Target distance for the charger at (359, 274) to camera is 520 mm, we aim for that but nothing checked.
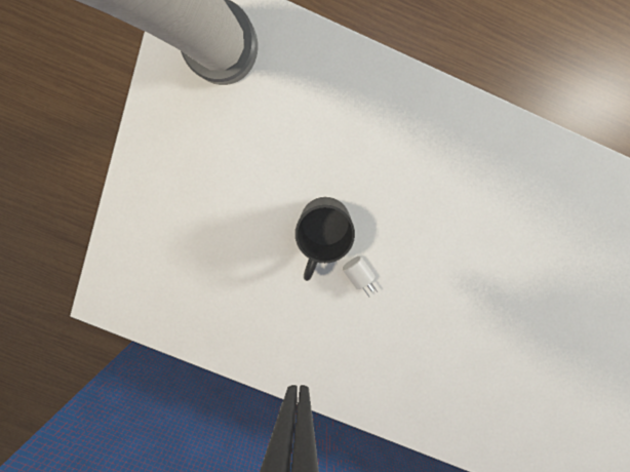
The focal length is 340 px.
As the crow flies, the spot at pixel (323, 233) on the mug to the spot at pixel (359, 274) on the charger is 72 mm.
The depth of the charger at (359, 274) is 437 mm.
